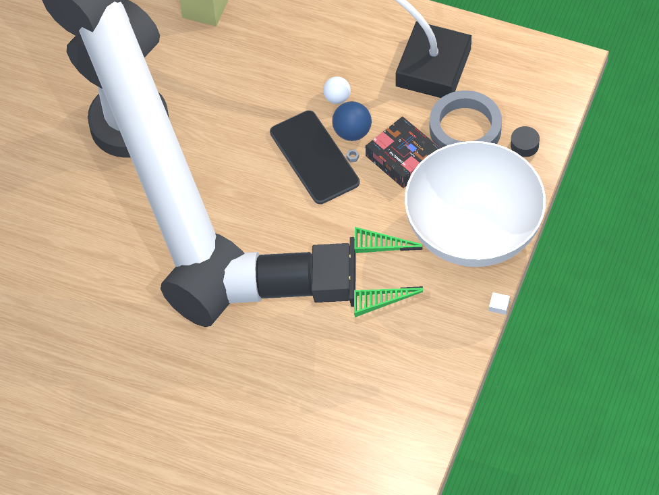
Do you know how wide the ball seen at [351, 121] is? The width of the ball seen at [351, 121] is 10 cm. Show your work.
Physical size ≈ 10.0 cm (your figure)
So the width is 10.0 cm.
